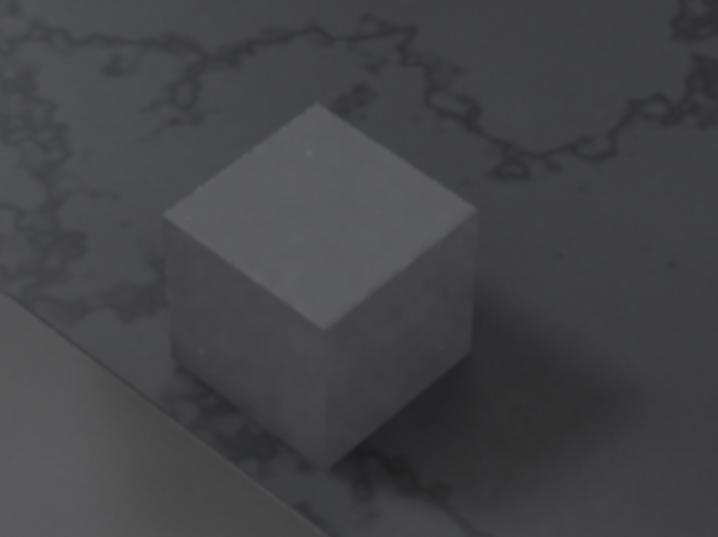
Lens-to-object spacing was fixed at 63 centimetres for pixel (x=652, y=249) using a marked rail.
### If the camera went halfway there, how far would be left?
It works out to 31.5 centimetres.

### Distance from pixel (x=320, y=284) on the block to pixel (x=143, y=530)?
It comes to 6.4 centimetres.

